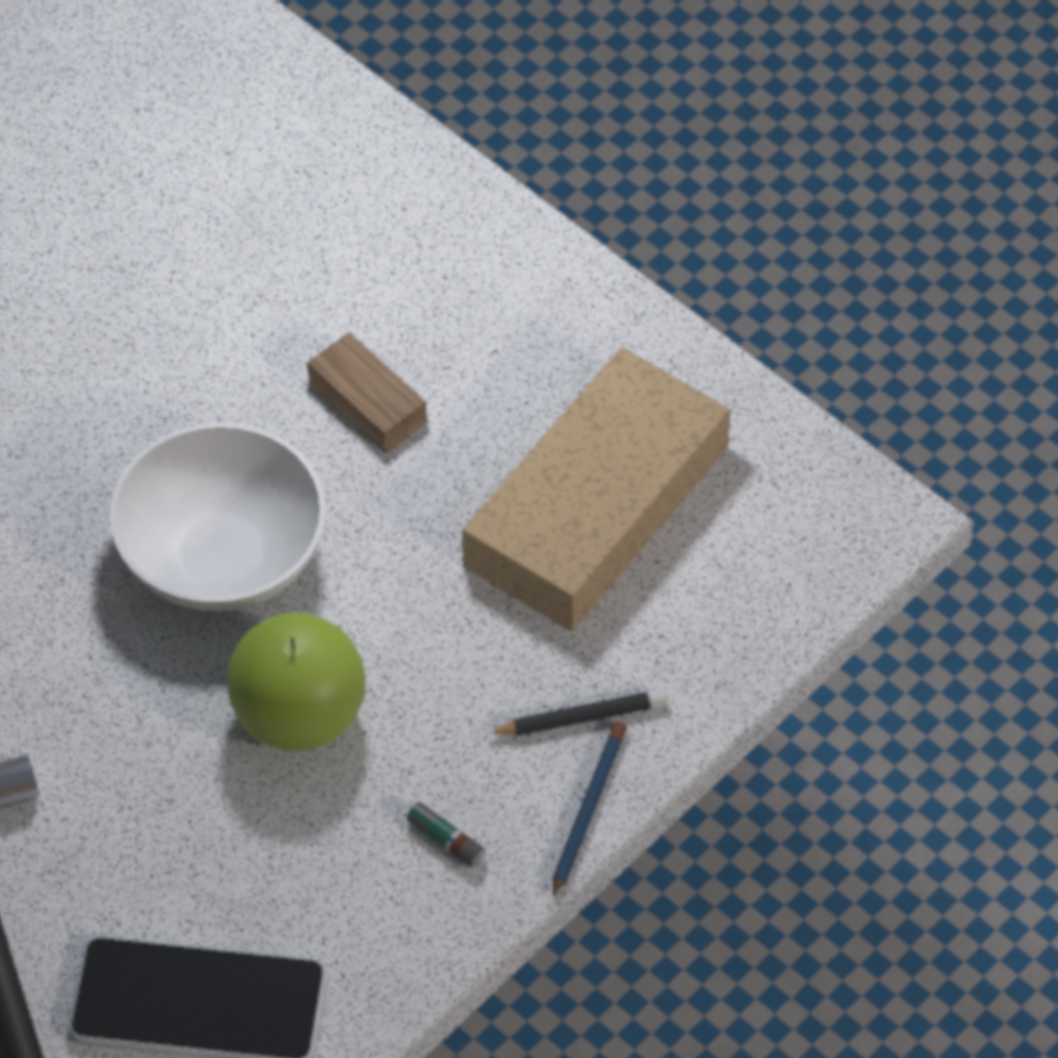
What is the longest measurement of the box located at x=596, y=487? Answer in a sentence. The longest visible dimension of the box located at x=596, y=487 is 0.6 feet.
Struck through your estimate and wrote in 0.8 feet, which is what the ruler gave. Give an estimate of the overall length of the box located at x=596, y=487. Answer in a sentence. Along its longest axis, the box located at x=596, y=487 measures 0.8 feet.
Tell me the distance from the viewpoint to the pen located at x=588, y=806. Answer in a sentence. The range from the camera to the pen located at x=588, y=806 is 11.5 feet.
